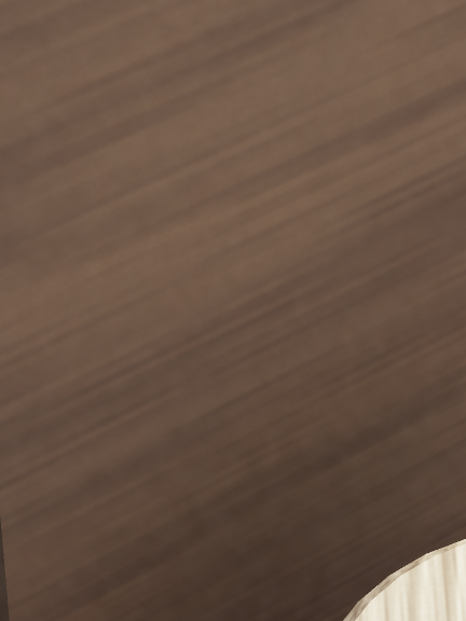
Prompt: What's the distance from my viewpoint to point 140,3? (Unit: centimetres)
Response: 27.5

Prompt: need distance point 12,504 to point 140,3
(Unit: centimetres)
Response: 8.4

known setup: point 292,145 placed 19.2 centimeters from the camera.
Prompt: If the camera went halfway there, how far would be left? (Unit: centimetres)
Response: 9.6

